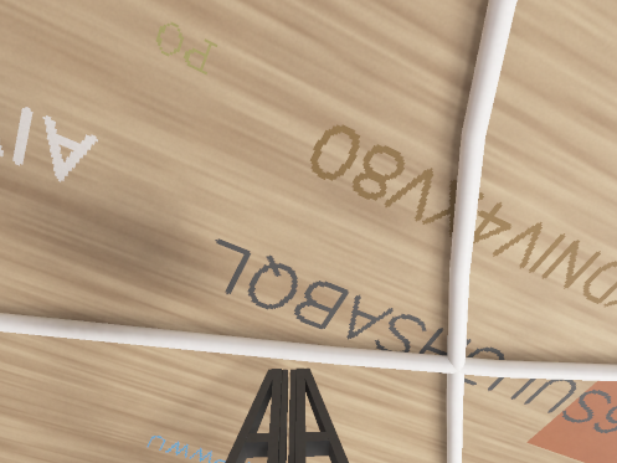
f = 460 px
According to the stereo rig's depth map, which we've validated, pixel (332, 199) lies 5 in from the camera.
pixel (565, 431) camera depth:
7 in
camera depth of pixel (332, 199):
5 in
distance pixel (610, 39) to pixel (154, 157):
4 in
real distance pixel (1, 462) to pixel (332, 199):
7 in
